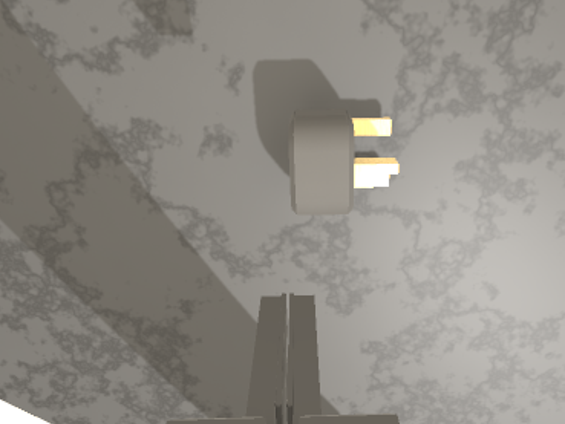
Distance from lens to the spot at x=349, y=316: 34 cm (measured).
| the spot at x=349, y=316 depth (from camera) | 34 cm |
